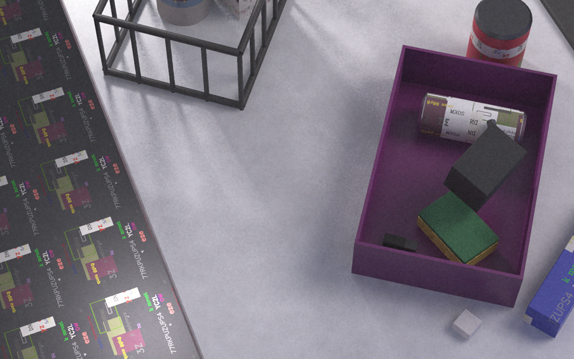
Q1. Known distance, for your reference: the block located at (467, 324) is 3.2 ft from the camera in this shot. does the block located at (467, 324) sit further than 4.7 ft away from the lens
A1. No.

